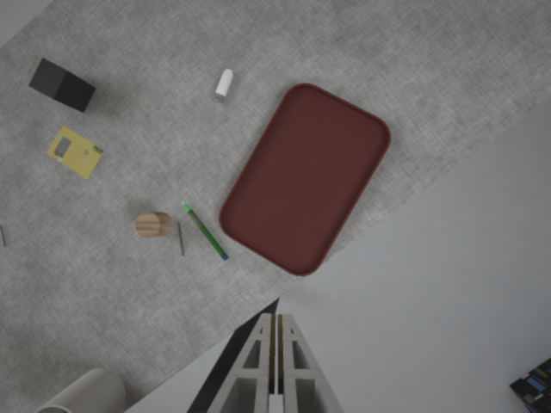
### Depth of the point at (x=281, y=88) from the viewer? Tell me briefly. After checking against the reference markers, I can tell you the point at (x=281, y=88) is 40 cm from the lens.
According to the information above, 40 cm.

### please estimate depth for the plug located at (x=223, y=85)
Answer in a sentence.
The depth is 40.1 cm.

